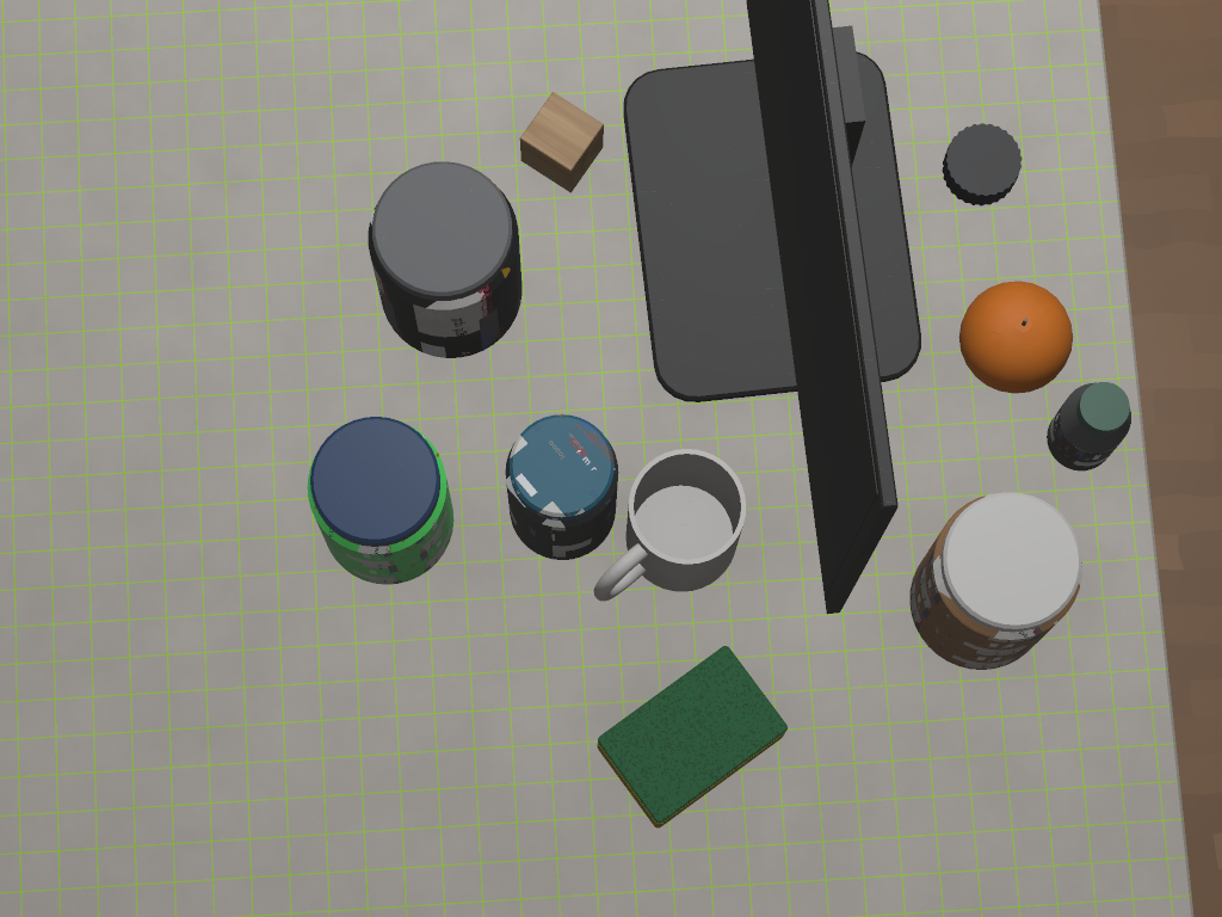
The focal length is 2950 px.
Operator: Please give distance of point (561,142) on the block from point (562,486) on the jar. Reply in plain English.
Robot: A straight line from point (561,142) on the block to point (562,486) on the jar would be 0.25 m long.
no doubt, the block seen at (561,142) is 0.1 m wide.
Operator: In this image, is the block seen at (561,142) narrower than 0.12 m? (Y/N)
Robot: Y.
